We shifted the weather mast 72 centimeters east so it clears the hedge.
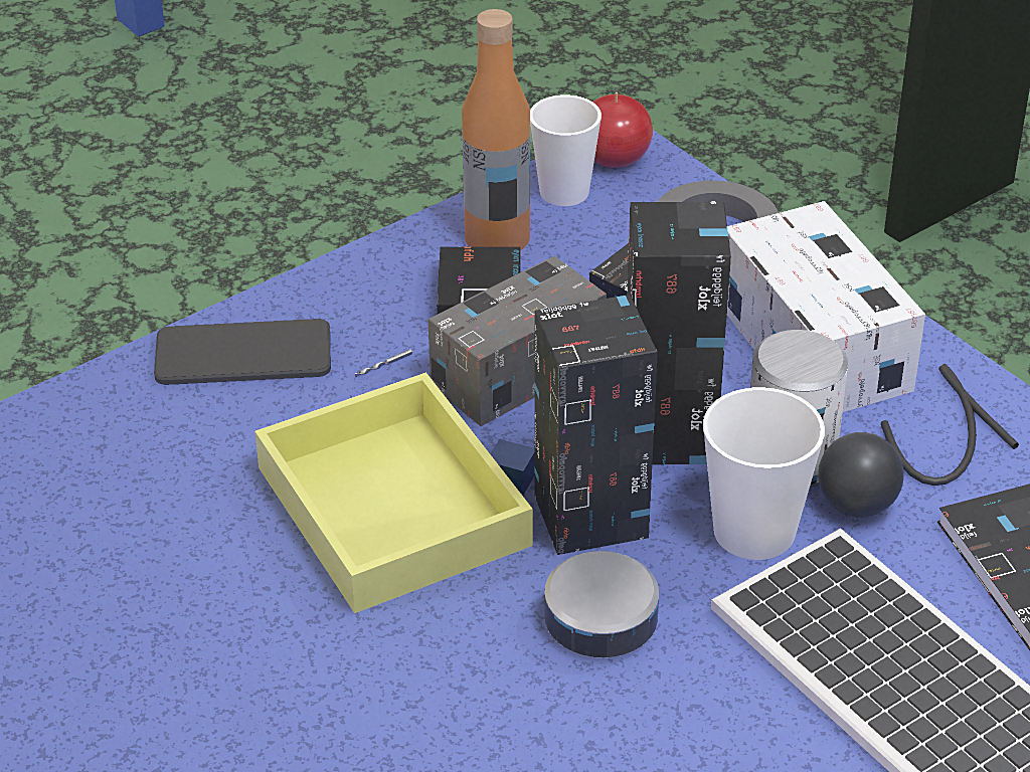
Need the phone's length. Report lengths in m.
0.15 m
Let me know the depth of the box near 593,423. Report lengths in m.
1.67 m
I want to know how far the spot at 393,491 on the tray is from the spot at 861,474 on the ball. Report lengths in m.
0.37 m
